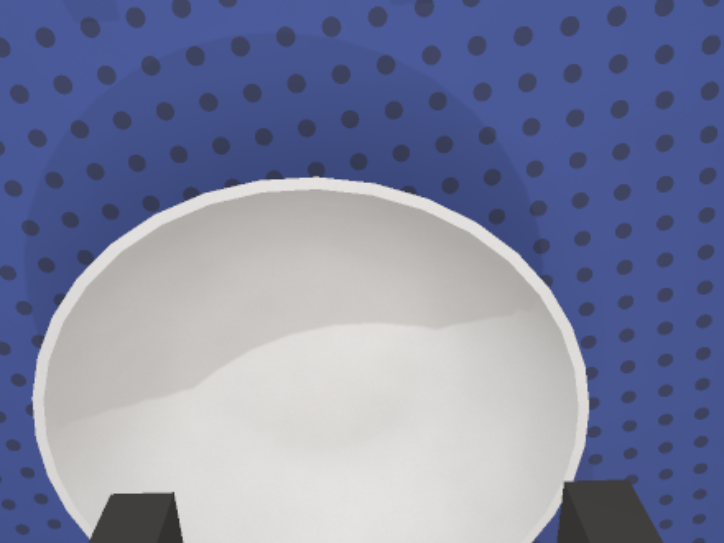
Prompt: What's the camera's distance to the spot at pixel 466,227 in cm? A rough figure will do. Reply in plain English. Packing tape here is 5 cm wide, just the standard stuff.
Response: Looks like 16 cm.

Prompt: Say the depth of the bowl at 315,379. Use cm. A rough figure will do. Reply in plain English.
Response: Somewhere near 22 cm.

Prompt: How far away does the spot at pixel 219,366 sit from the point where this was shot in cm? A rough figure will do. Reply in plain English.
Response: Somewhere near 22 cm.

